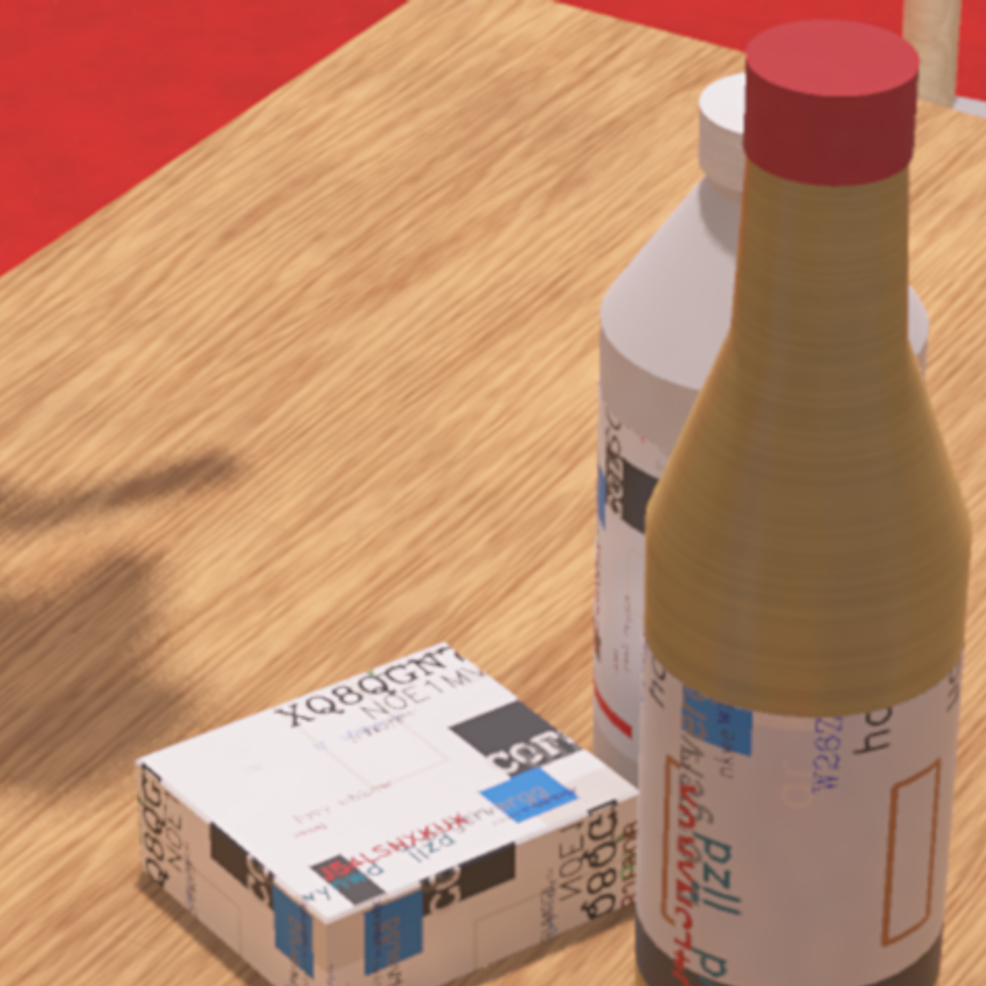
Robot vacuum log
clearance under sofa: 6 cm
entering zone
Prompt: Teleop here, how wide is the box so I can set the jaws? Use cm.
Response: 9 cm

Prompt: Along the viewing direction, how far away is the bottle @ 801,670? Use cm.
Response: 80.2 cm

